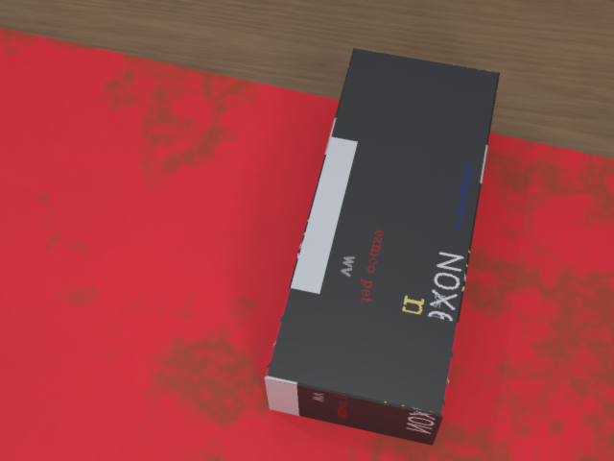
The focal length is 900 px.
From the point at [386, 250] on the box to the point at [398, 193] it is 1.1 inches.
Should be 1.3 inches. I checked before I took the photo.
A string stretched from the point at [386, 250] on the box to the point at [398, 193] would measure 1.3 inches.
